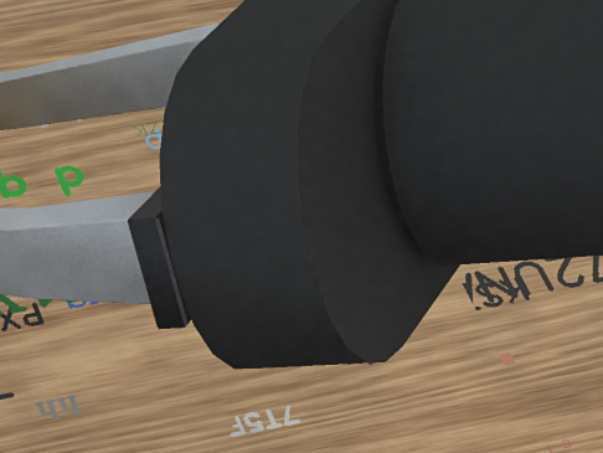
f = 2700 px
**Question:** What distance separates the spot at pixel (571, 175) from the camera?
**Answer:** Around 45.6 centimetres.

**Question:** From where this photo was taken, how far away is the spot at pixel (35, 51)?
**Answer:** Around 170.9 centimetres.

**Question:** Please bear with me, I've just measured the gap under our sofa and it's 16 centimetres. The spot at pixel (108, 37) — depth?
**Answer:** Around 172.7 centimetres.

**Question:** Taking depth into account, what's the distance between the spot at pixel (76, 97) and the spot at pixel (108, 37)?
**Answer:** Around 117.5 centimetres.

